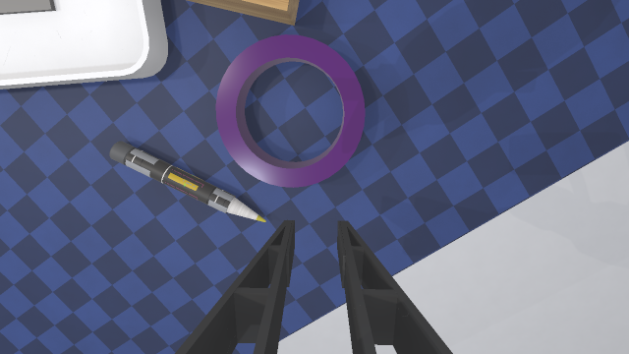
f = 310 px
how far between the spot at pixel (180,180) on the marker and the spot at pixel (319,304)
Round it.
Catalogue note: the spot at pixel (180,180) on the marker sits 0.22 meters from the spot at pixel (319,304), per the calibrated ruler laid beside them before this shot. 0.22 meters
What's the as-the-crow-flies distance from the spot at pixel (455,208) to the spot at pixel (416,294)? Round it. around 1.29 meters
